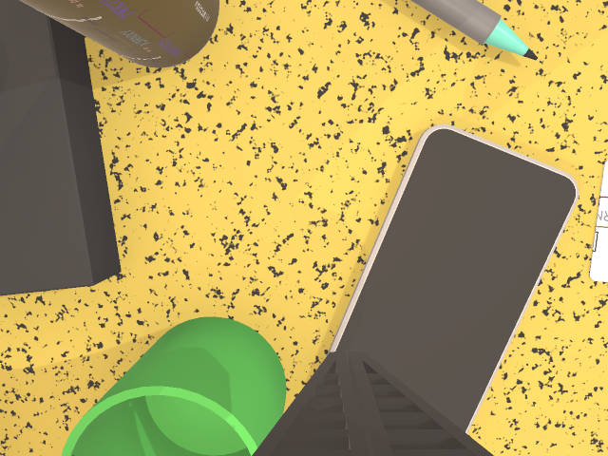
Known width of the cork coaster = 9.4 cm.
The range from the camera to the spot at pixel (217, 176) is 23.5 cm.
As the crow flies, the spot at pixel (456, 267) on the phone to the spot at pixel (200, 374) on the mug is 11.7 cm.
